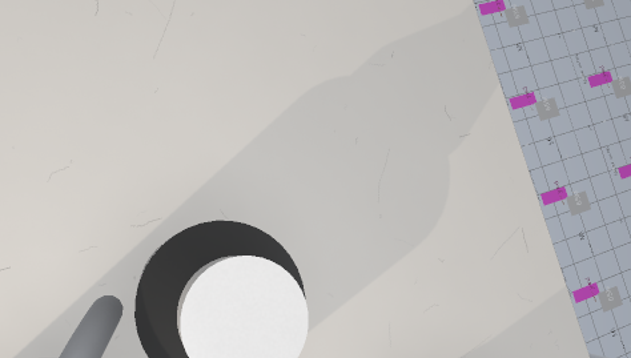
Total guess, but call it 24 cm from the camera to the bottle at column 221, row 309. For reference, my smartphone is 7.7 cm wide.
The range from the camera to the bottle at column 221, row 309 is 11 cm.
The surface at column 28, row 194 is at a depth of 21 cm.
